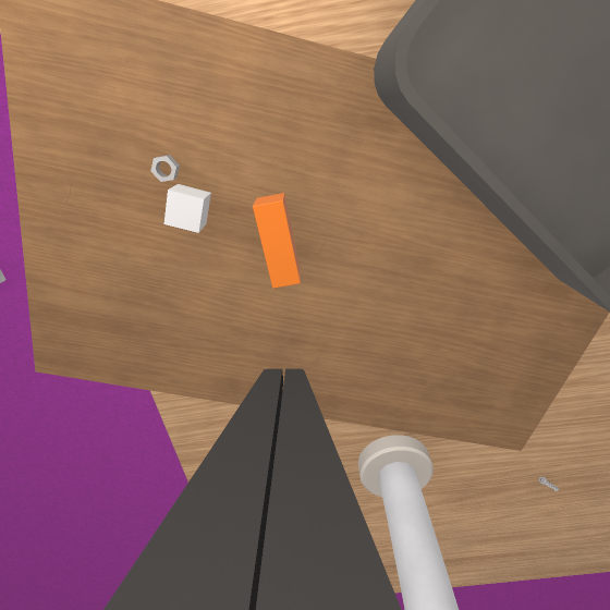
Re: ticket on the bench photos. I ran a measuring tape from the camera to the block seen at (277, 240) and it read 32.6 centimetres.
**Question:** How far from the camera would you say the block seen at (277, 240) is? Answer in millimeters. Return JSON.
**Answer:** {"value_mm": 326}

